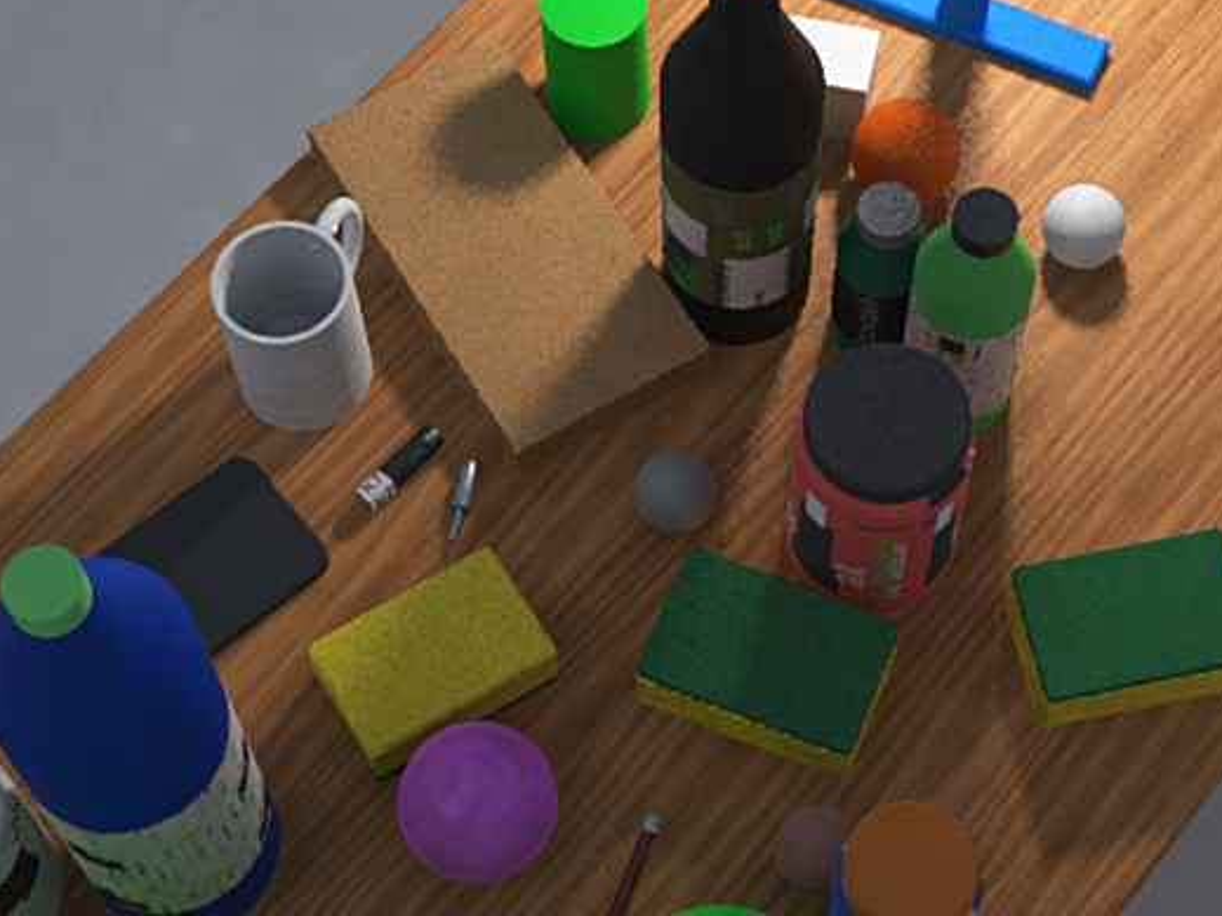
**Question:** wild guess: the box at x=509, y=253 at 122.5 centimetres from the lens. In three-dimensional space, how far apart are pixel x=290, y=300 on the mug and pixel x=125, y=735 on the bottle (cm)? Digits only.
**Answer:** 37.9

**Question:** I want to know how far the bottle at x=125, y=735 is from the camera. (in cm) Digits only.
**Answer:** 101.4

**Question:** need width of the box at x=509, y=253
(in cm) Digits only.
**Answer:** 11.4

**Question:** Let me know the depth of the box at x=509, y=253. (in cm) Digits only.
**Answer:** 136.2

